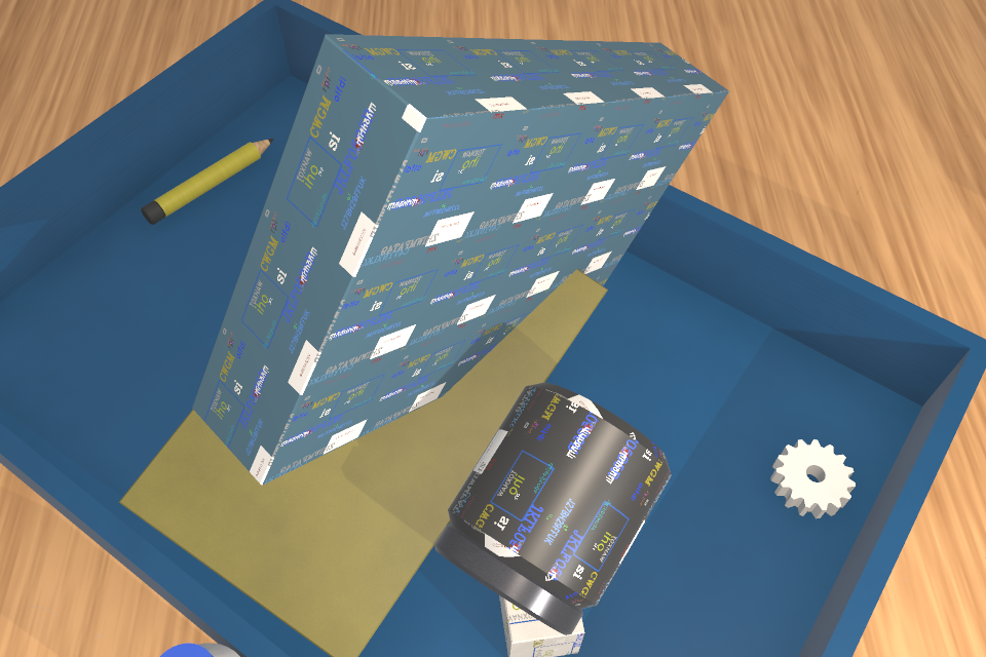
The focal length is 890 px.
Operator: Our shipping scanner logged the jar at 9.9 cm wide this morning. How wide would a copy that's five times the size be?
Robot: 49.5 cm
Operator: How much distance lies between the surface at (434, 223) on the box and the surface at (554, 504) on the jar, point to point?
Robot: 17.5 cm
